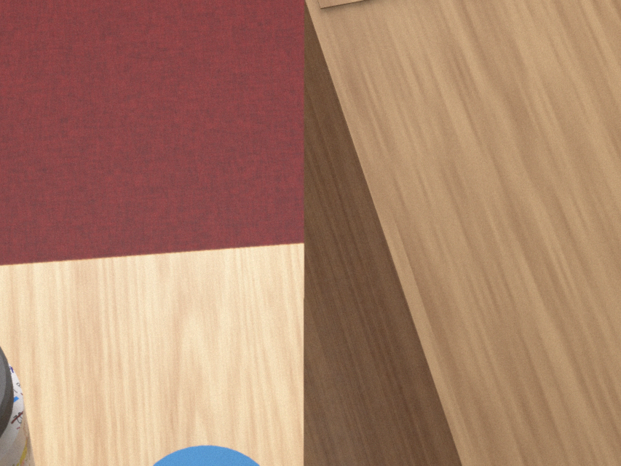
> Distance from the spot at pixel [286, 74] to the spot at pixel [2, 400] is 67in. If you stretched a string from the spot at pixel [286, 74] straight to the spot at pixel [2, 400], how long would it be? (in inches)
67
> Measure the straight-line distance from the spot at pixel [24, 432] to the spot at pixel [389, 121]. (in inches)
18.4
